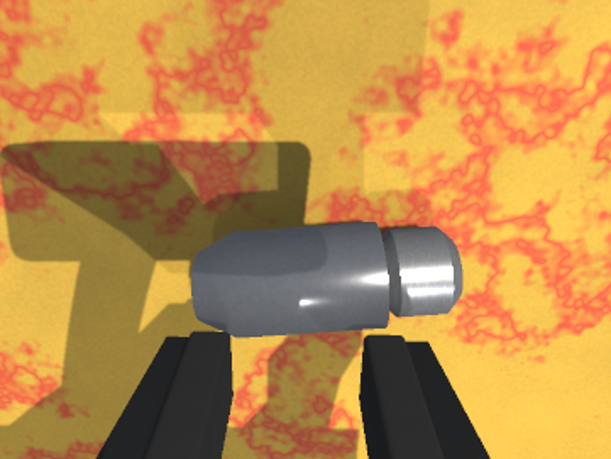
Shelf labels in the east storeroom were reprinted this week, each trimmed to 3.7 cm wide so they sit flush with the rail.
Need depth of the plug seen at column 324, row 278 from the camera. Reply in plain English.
Its depth is about 7.6 cm.
